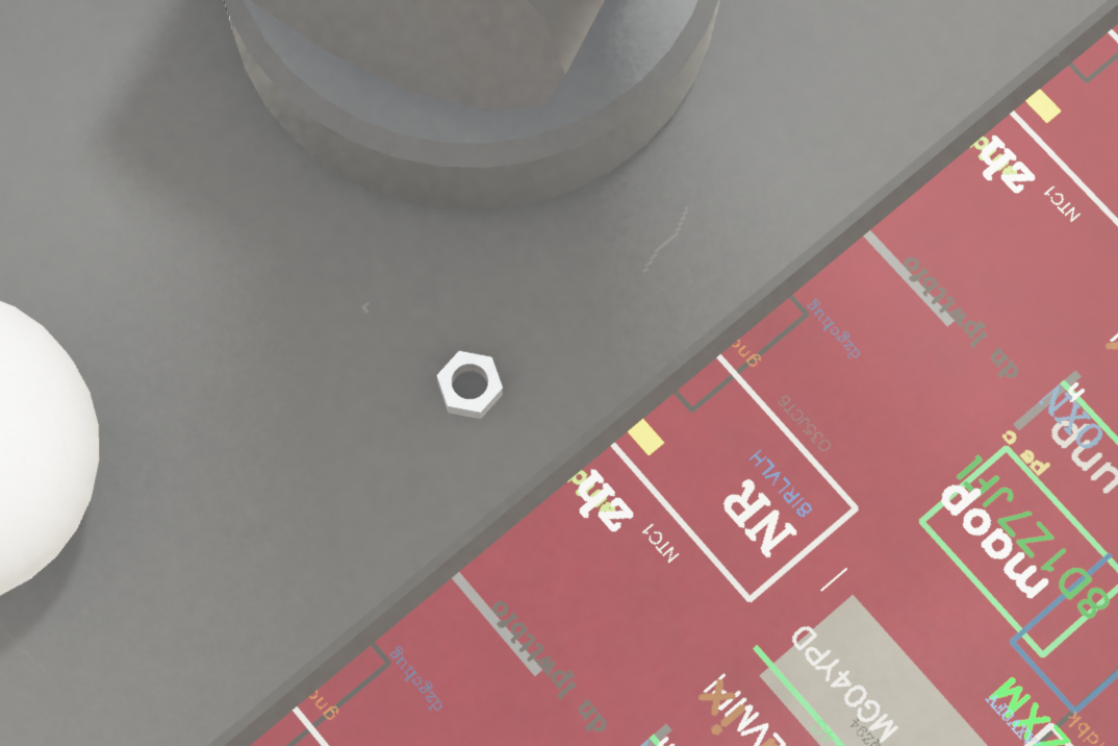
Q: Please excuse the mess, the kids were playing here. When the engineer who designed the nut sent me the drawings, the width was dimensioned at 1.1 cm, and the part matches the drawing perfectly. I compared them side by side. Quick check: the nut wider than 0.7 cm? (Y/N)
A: Y
